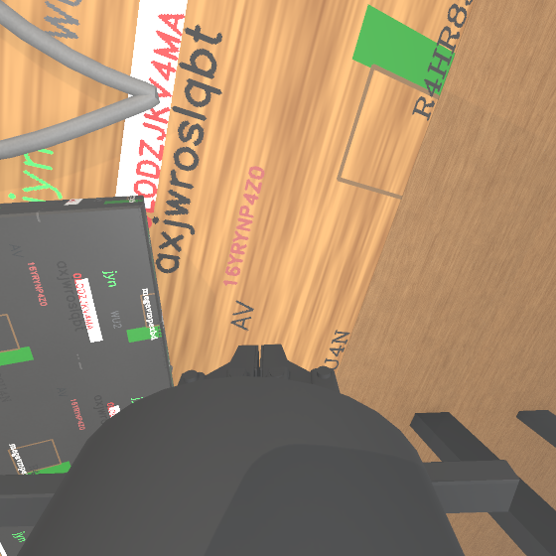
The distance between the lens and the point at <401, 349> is 152.3 centimeters.
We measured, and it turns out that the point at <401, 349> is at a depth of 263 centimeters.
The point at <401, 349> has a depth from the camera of 263 centimeters.
